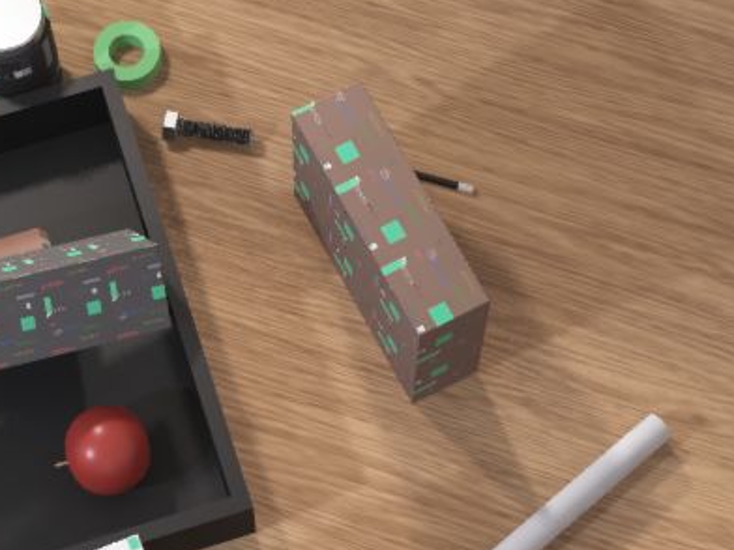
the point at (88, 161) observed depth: 197 cm
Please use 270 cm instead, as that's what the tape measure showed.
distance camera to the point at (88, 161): 270 cm
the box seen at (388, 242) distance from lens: 243 cm
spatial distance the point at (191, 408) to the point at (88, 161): 33 cm
